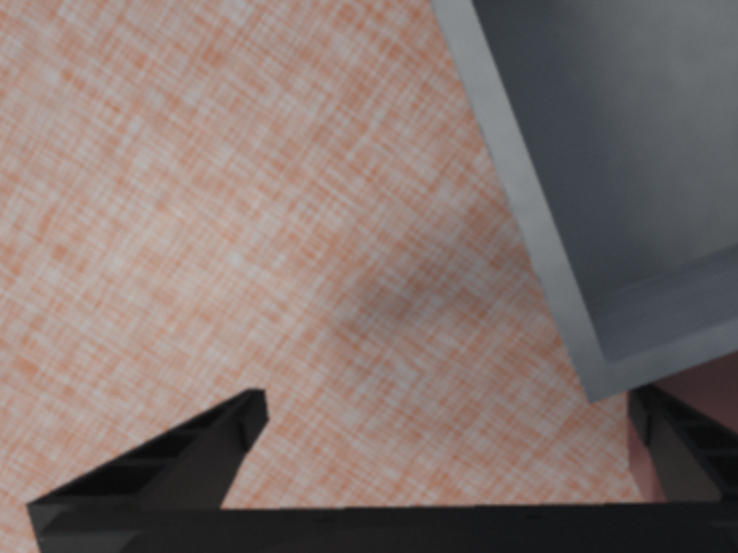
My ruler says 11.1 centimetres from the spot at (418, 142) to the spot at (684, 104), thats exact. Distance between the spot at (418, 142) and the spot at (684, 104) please 11.1 centimetres
